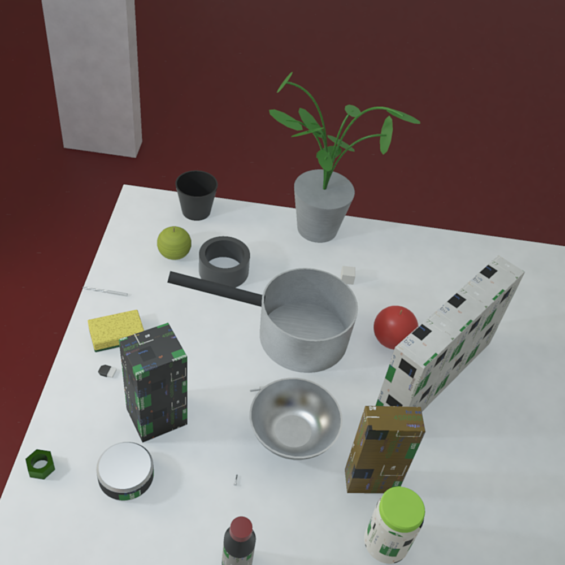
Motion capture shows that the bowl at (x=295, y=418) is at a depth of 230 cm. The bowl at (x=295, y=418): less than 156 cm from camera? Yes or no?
no

